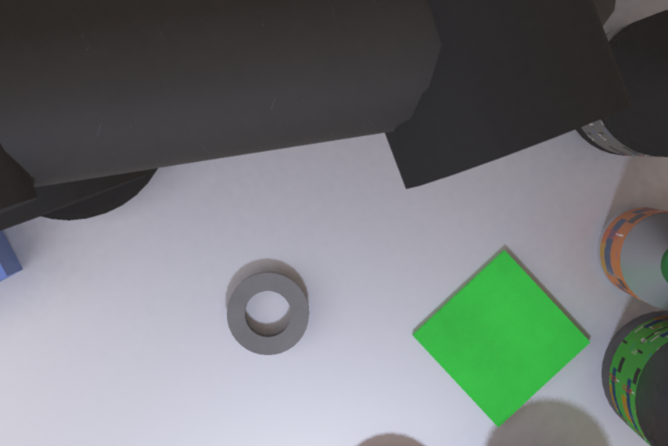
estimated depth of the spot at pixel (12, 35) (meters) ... 0.802
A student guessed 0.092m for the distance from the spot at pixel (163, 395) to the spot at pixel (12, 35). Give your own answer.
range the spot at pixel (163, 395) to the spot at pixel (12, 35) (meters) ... 0.682
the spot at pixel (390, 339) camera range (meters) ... 1.455
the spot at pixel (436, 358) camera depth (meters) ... 1.447
